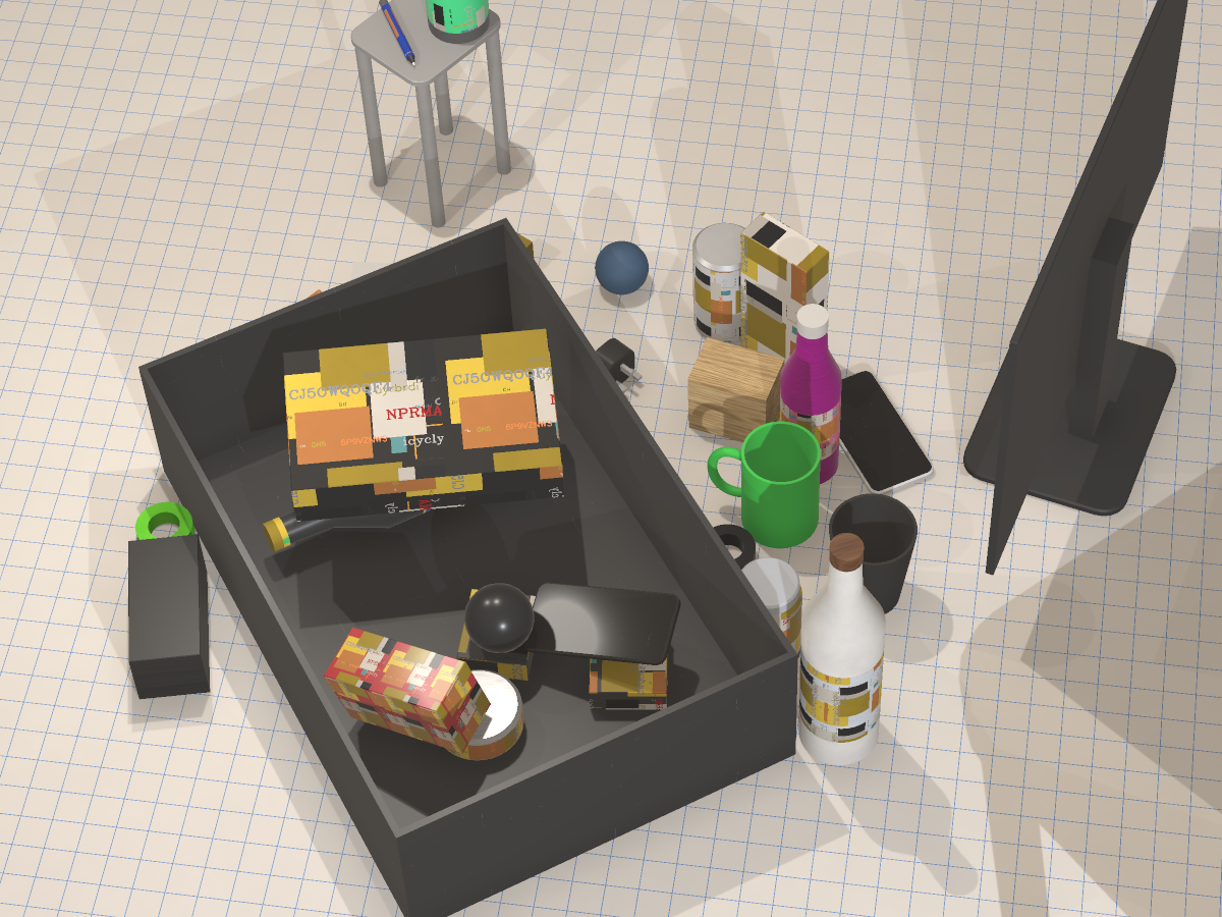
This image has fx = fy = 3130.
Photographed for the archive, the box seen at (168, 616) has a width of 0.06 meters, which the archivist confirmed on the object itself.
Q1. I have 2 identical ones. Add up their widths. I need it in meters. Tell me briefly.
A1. That comes to 0.12 meters.

